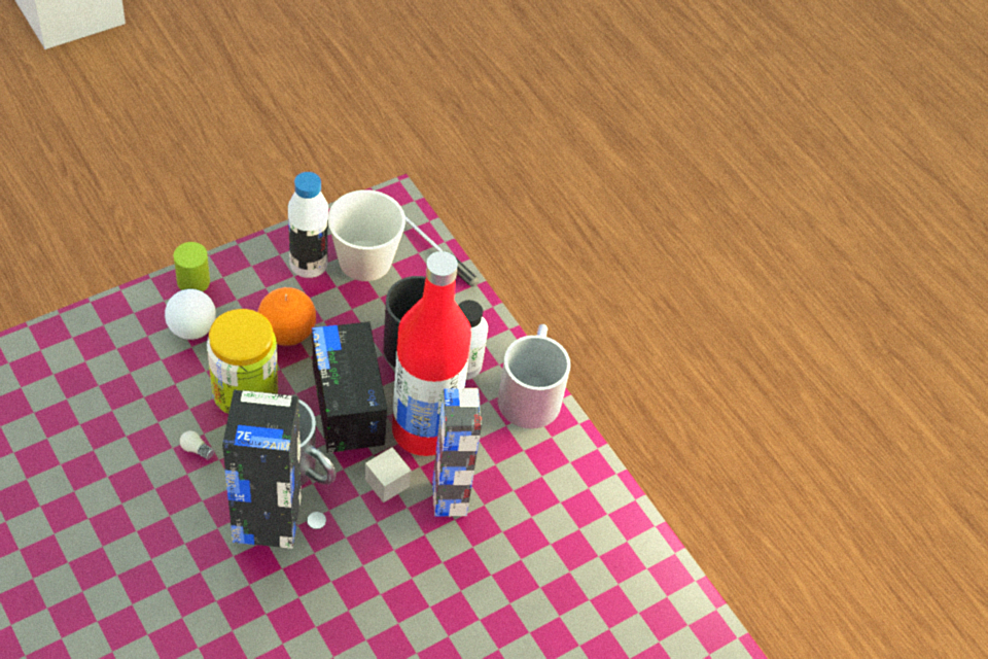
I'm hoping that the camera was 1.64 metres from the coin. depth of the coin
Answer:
1.6 metres
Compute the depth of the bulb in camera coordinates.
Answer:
1.62 metres
